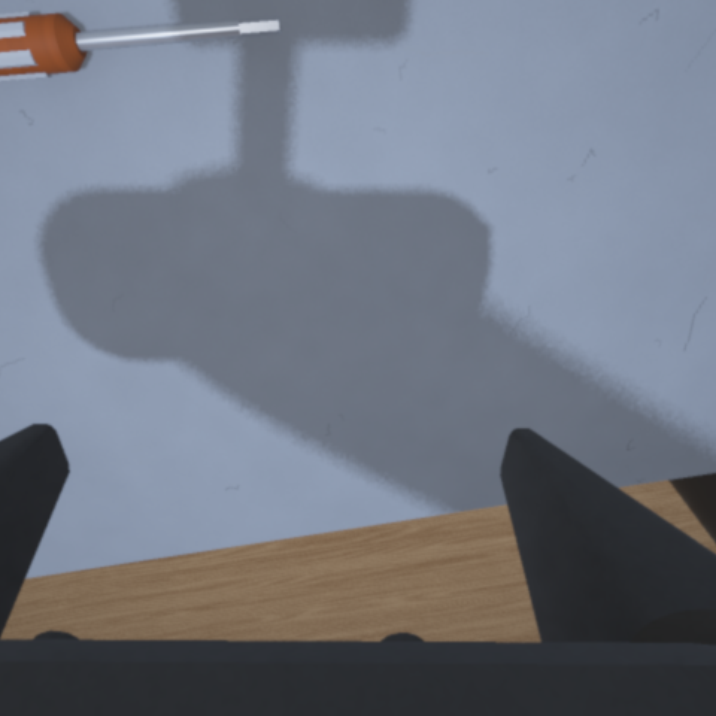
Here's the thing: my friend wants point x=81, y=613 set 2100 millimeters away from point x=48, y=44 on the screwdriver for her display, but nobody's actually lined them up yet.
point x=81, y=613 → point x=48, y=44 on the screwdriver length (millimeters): 2062
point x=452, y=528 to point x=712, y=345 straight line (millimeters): 1485
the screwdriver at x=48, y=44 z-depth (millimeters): 118
